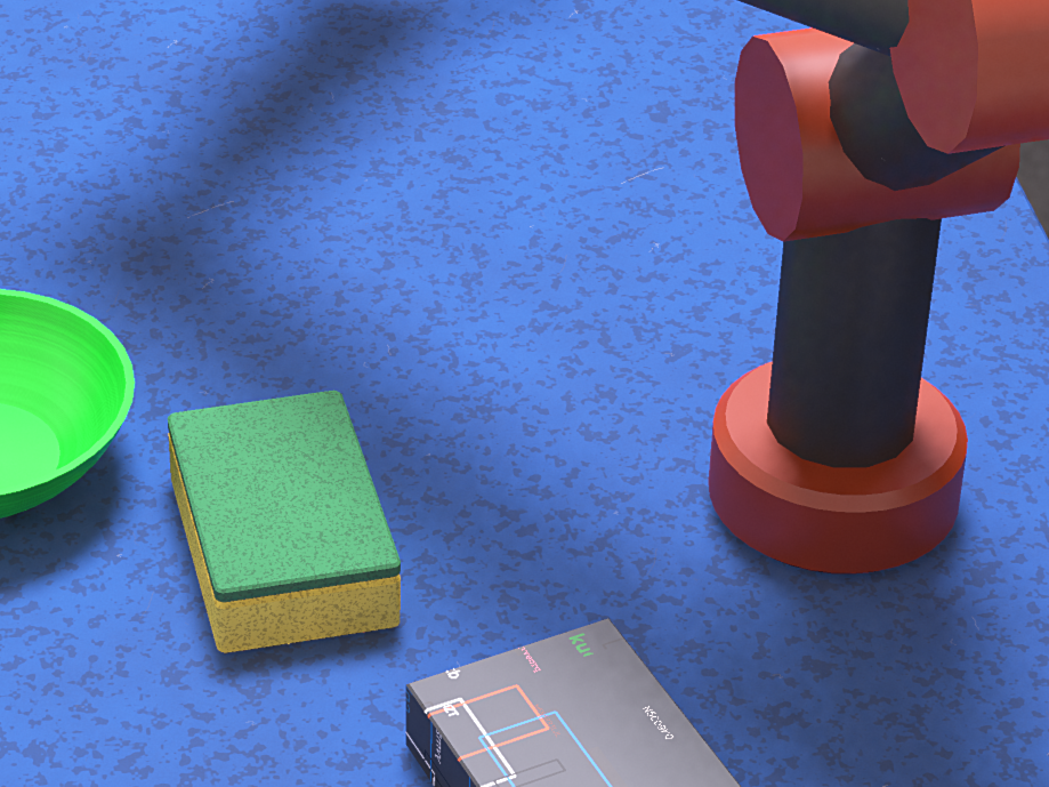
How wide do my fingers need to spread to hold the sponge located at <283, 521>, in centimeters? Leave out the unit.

6.6

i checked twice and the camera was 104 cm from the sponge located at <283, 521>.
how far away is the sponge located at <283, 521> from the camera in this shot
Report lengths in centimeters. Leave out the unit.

104

